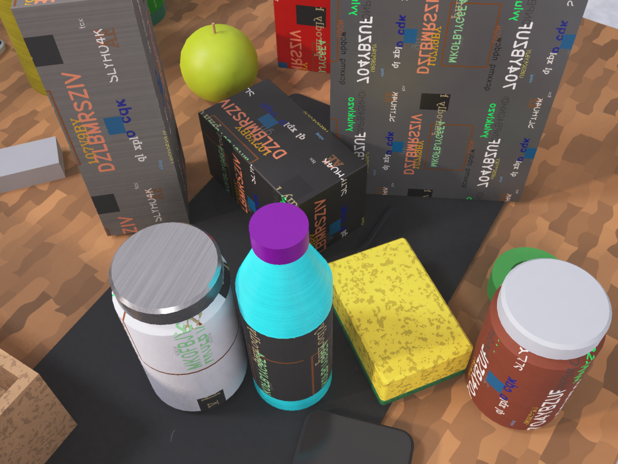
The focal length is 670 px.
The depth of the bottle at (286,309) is 35 cm.
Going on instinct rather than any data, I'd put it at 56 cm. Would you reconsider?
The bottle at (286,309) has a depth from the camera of 35 cm.
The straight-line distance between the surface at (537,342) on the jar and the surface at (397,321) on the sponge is 11 cm.
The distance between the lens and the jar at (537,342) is 35.2 cm.
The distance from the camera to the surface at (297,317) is 35.4 cm.
